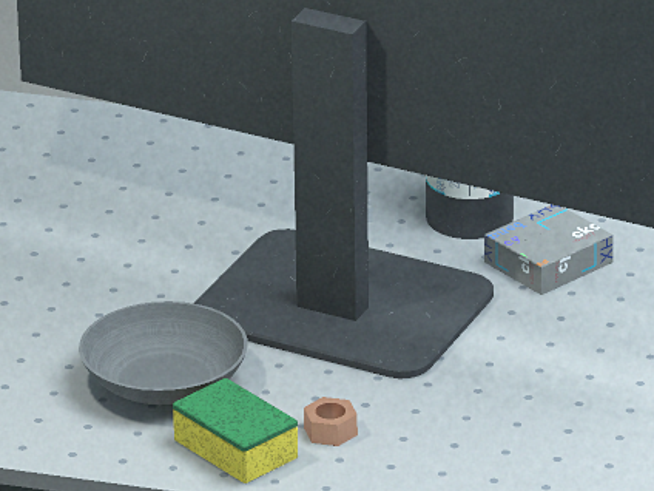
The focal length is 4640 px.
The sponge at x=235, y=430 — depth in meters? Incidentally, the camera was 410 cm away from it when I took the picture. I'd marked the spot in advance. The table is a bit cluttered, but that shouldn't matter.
4.1m

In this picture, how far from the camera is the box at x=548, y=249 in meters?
Around 4.38m

